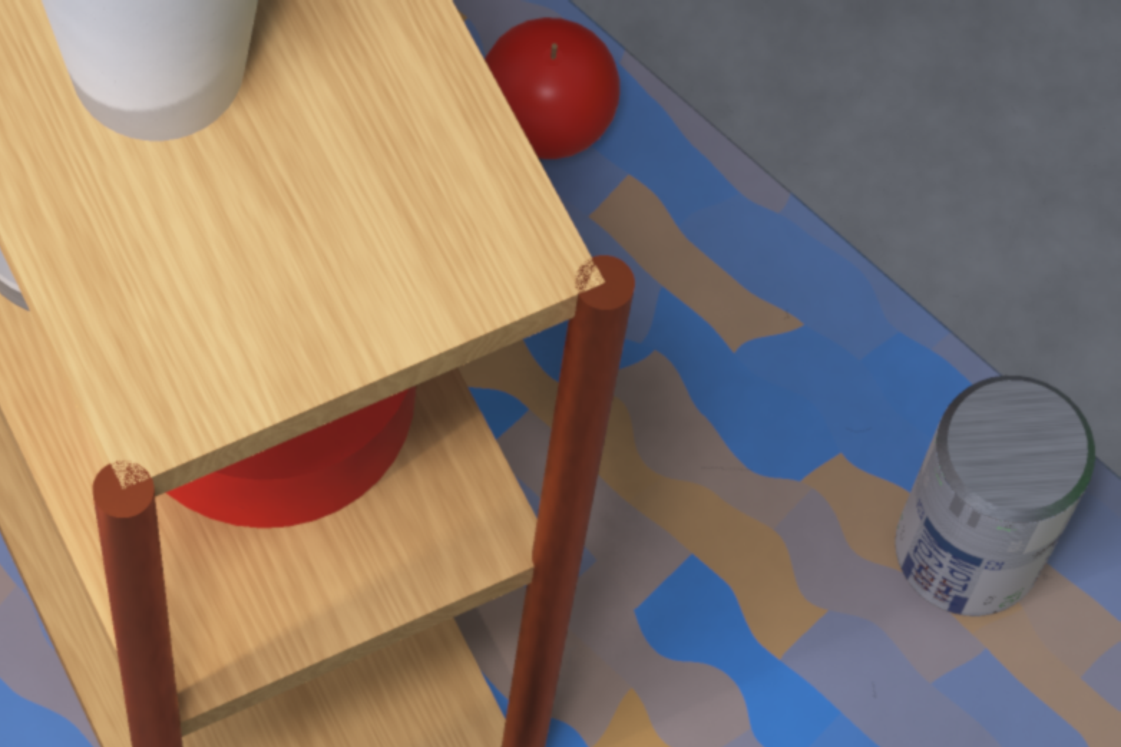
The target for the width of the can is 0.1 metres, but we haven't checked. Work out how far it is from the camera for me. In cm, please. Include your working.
Actual size ≈ 6.5 cm
Edge pixels: (923, 460), (1063, 530)
Size in the image = √((1063 - 923)² + (530 - 460)²) = 157 px
Focal length ≈ 3640 px
Depth = focal length × actual size / size in the image = 3640 × 6.5 / 157 = 150.7 cm
